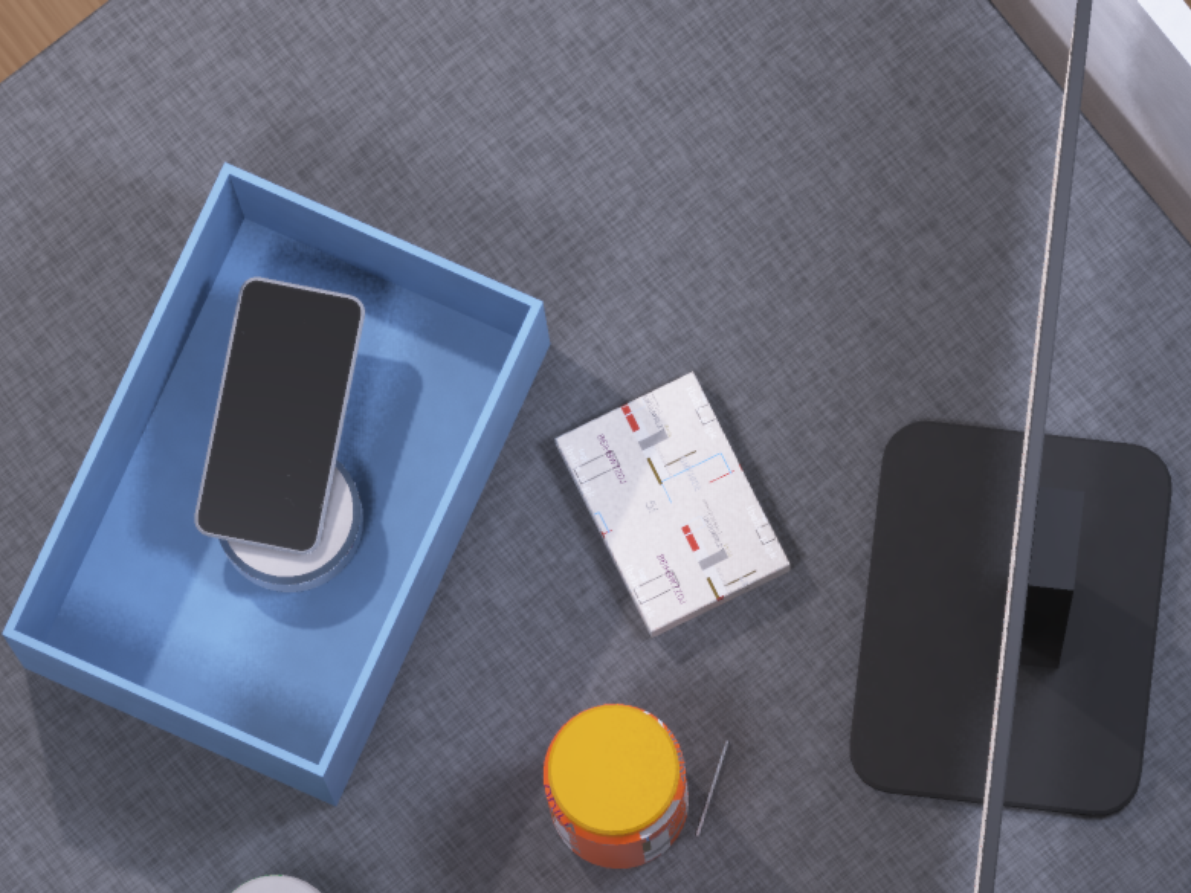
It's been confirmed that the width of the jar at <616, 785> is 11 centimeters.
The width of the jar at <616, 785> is 11 centimeters.
